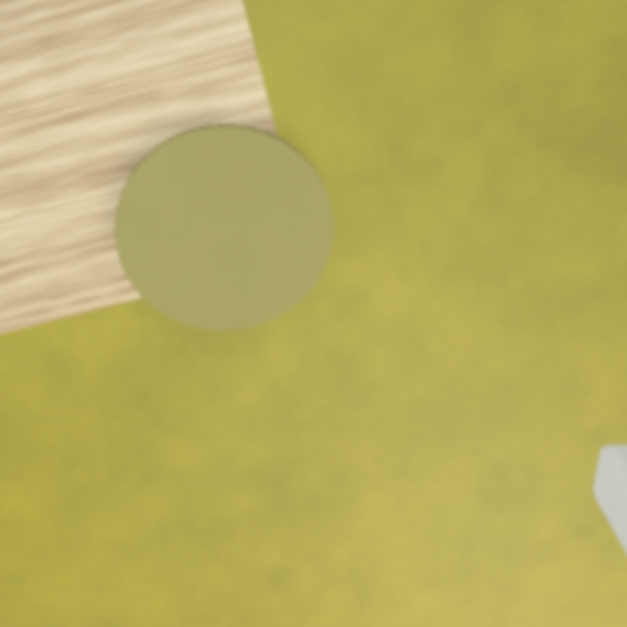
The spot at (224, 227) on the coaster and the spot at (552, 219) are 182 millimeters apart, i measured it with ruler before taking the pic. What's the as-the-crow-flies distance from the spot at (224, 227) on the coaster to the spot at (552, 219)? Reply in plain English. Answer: The answer is 182 millimeters.
